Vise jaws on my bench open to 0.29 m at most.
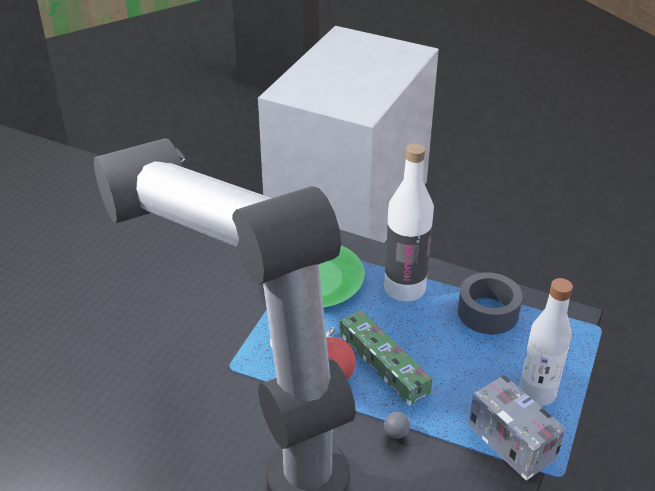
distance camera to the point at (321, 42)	3.08 m
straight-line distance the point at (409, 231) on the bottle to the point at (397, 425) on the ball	0.33 m
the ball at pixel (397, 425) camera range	1.34 m
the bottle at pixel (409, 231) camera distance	1.5 m
